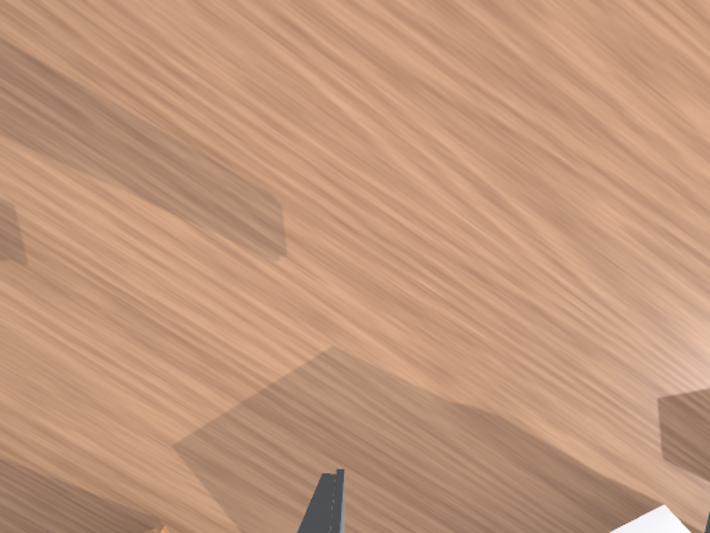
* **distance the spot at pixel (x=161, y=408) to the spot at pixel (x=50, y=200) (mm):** 68
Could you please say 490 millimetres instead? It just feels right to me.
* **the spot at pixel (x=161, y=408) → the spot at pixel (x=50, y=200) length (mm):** 68
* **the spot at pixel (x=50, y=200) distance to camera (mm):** 120
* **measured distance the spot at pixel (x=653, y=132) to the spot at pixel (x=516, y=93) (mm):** 39
